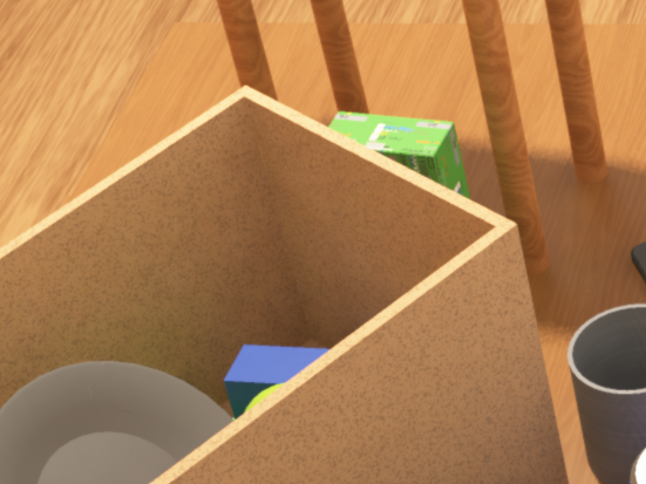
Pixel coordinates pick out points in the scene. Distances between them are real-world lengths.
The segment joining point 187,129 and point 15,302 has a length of 0.16 m.
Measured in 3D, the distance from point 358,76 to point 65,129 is 1.29 m.
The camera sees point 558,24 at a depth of 1.69 m.
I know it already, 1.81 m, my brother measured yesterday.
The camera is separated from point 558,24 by 1.81 m.
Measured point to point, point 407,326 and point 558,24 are 0.43 m apart.
